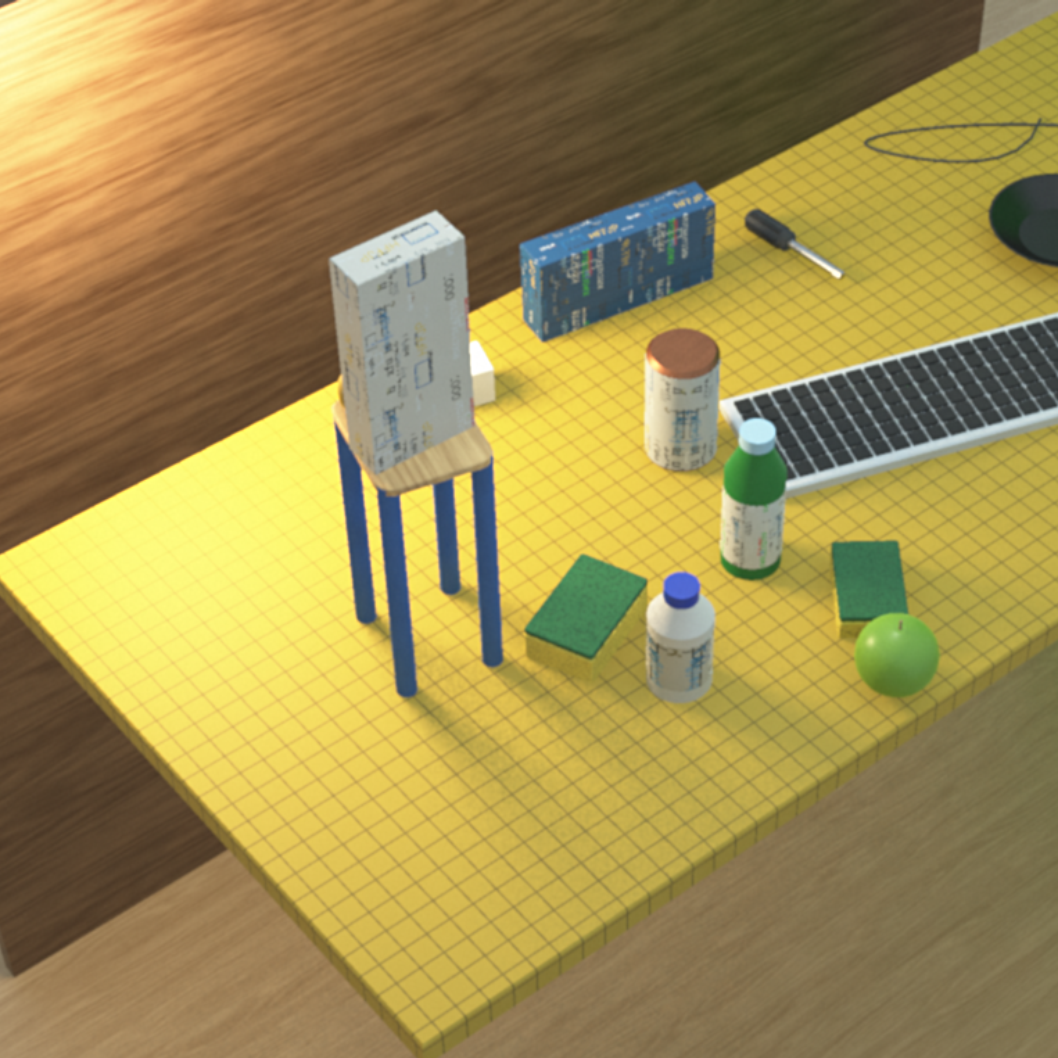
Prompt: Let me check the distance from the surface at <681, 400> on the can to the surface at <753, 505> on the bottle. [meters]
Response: 0.14 m

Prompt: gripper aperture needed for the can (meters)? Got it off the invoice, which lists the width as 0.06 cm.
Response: That 0.06 cm doesn't fit this picture. I'd estimate 0.06 m.

